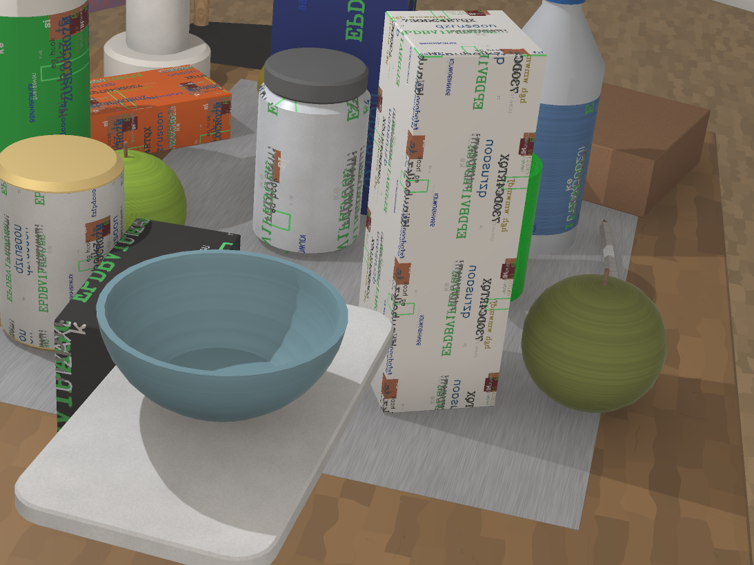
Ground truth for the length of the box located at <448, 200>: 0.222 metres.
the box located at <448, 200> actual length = 0.222 metres
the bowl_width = 0.085 metres
